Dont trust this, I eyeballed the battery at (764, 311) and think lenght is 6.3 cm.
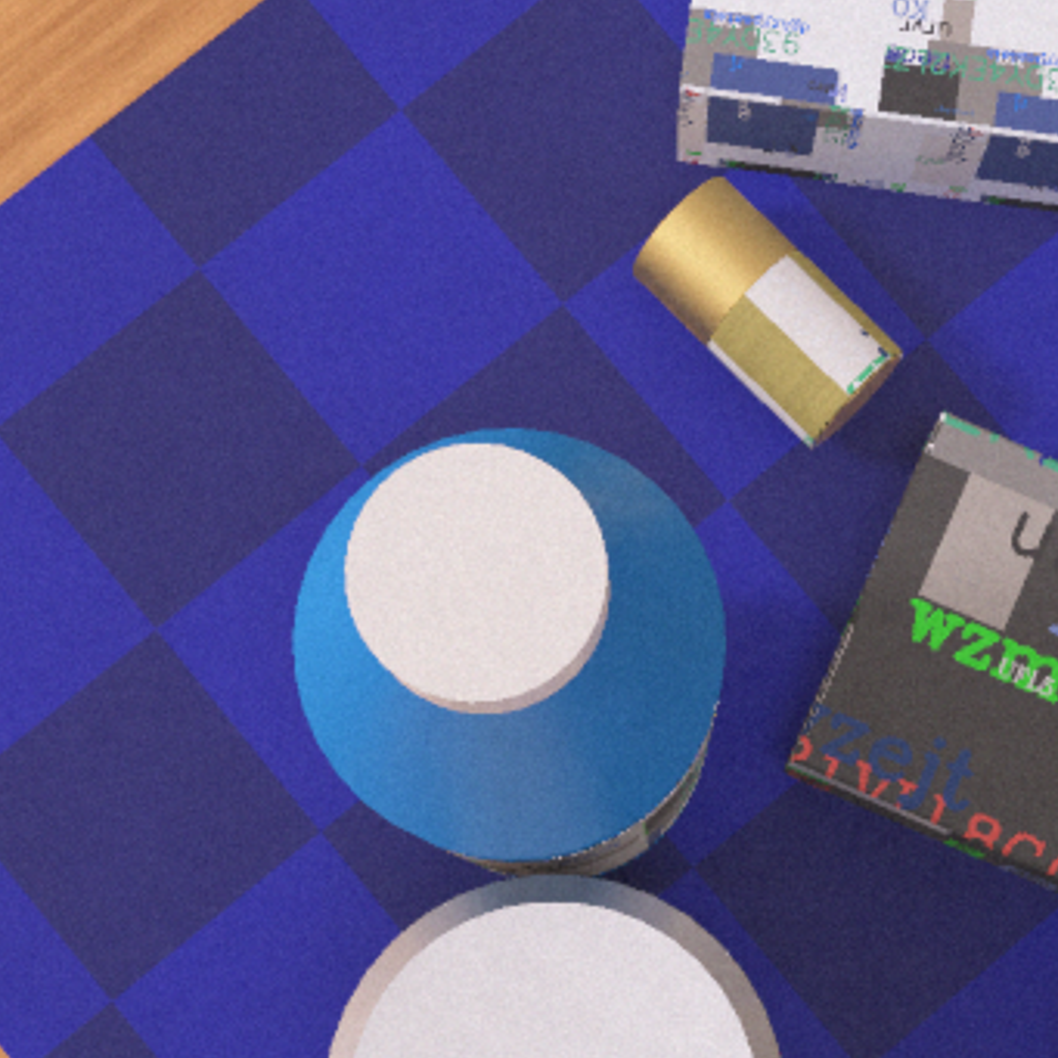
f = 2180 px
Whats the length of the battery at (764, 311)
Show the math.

Distance ≈ 41.6 cm
Endpoints: (669, 214), (860, 405)
Size in the image = √((860 - 669)² + (405 - 214)²) = 270 px
True size = distance · size in the image / focal length = 41.6 · 270 / 2180 = 5.2 cm
